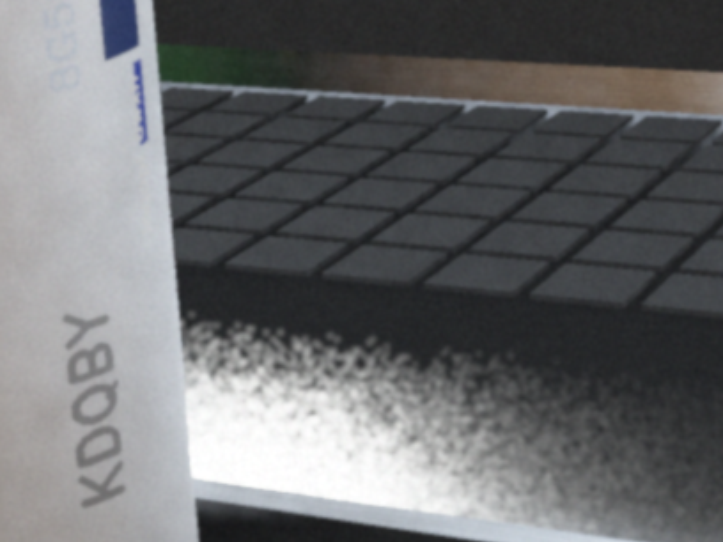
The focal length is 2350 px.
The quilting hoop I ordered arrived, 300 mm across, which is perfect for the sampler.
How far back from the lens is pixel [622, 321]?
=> Approx. 372 mm
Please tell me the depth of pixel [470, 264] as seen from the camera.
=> Approx. 400 mm
